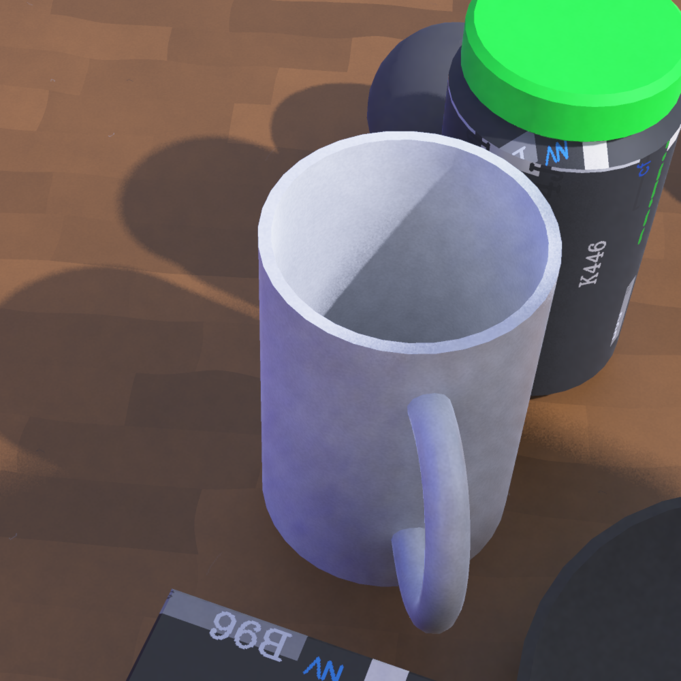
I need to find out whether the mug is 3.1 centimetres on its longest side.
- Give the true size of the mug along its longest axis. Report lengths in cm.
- 12.1 centimetres
